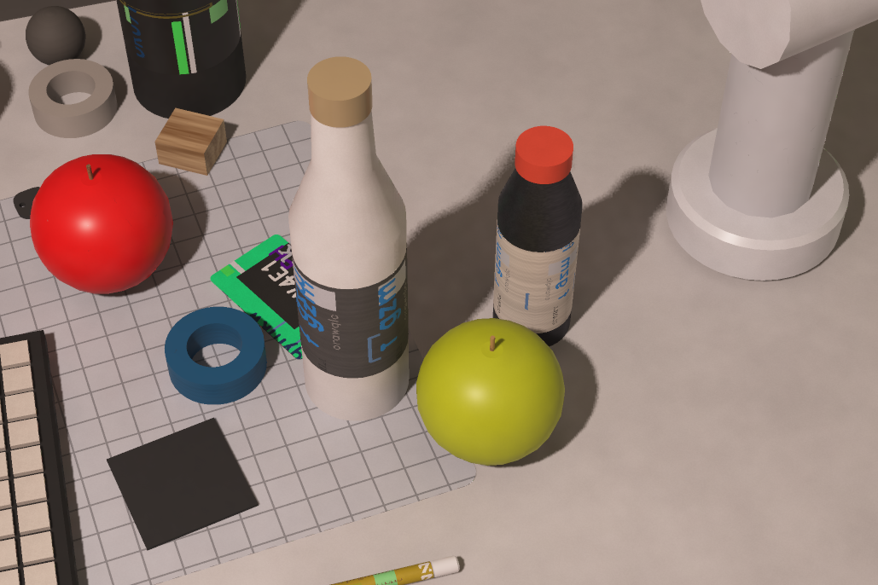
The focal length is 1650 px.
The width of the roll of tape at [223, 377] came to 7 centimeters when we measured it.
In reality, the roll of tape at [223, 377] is 7 centimeters wide.
